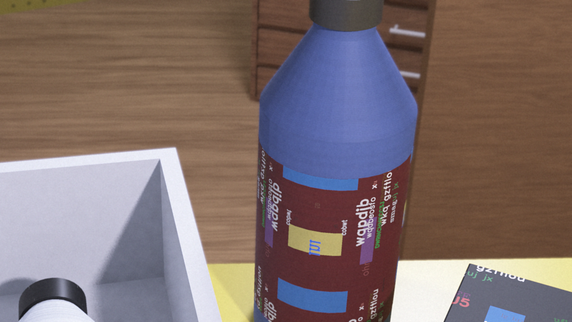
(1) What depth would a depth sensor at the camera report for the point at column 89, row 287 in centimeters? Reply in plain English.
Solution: Around 47.6 centimetres.
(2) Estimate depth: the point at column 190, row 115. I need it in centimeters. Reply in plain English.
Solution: Roughly 237.9 centimetres from the viewpoint.
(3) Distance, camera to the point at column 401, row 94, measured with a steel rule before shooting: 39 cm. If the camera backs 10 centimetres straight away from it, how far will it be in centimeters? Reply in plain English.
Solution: It works out to 49 centimetres.
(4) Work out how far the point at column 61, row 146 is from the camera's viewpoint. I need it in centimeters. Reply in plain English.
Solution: It's 222.6 centimetres away.
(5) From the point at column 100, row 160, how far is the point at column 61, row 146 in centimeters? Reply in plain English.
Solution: 183.7 centimetres
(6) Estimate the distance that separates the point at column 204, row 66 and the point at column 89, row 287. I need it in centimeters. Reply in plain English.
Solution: It comes to 216.9 centimetres.
